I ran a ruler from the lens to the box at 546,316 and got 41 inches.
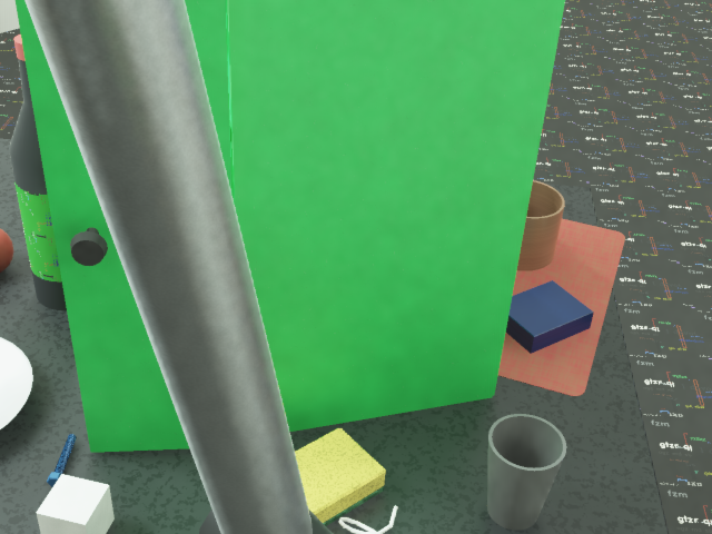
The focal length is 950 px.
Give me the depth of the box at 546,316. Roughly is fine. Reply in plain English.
In camera coordinates, the box at 546,316 has a depth of 41 inches.

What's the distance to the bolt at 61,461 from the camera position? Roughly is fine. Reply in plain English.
Along the camera's viewing axis, the bolt at 61,461 is 34 inches out.

